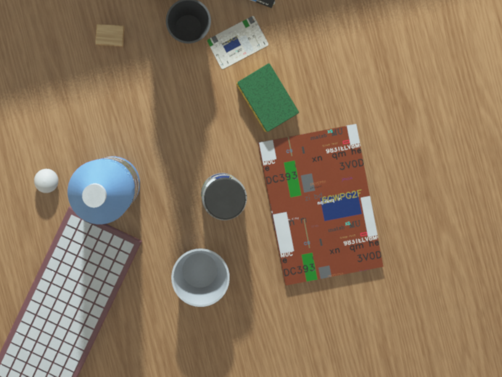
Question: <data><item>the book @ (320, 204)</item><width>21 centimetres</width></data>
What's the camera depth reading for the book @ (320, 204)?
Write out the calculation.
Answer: Real size ≈ 21.0 cm (as stated)
Edges: (271, 214), (369, 195)
Size in the image = √((369 - 271)² + (214 - 195)²) = 100 px
Focal length ≈ 920 px
Depth = focal length · real size / size in the image = 920 · 21.0 / 100 = 193.2 cm
